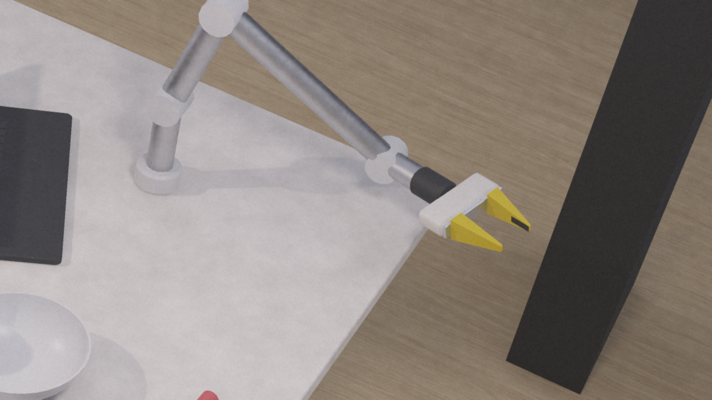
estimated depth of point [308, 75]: 2.3 m
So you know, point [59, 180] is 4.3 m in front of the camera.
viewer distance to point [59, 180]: 4.3 m
